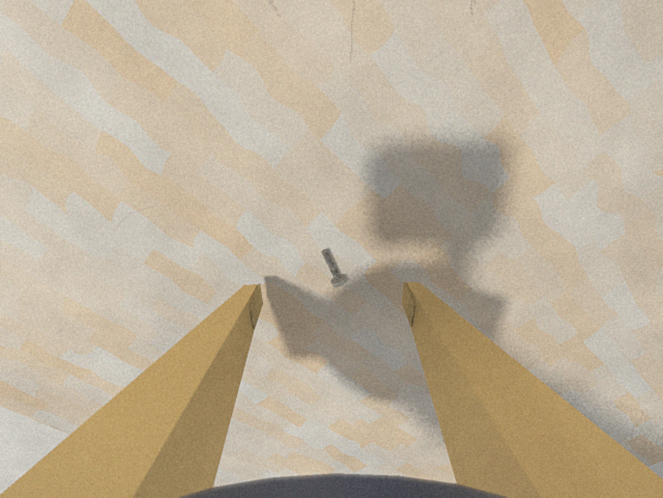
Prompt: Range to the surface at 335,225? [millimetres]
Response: ~126 mm

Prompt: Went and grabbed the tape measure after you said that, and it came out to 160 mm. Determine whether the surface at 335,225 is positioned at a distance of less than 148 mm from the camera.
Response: no

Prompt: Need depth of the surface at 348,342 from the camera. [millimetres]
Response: ~198 mm

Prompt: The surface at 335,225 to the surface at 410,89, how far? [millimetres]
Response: ~74 mm

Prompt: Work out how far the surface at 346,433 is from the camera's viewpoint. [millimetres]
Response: ~241 mm

